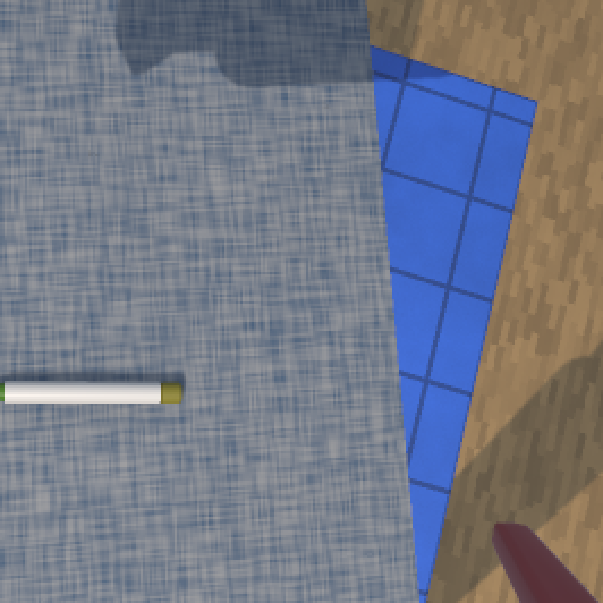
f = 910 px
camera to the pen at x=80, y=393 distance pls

13.8 inches.

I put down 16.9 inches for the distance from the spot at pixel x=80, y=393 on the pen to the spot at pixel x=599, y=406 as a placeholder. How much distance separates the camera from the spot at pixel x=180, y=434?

14.5 inches.

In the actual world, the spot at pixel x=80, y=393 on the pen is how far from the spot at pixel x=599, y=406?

40.7 inches.

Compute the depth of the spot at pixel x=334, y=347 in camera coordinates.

15.3 inches.

